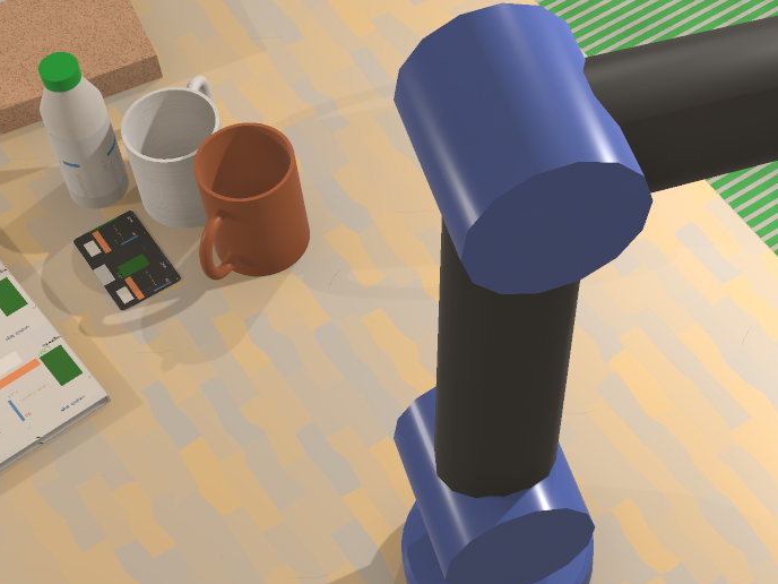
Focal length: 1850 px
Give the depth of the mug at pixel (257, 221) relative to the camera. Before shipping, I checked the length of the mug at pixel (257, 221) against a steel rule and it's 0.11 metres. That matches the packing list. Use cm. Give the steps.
Real size = 11.0 cm (as stated)
Edges: (245, 122), (256, 275)
Size in pixels = √((256 - 245)² + (275 - 122)²) = 153 px
Distance from the camera = focal length · real size / size in pixels = 1850 · 11.0 / 153 = 133.0 cm
